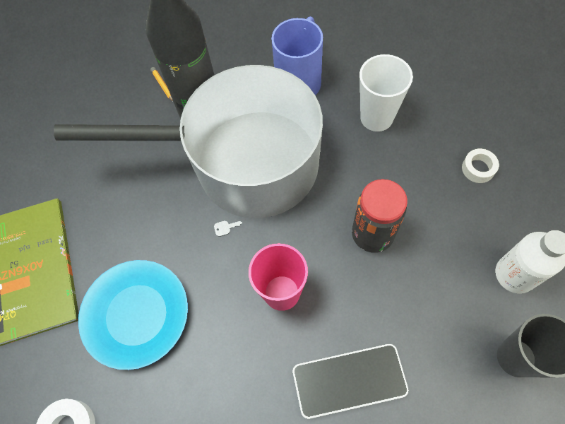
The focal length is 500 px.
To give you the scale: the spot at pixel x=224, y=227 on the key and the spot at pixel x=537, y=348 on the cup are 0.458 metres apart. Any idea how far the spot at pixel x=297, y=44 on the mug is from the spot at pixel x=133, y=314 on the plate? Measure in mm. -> 498mm.
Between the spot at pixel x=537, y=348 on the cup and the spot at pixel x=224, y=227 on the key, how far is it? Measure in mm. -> 458mm.
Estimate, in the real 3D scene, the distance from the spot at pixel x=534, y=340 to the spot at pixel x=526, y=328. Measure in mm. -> 35mm.
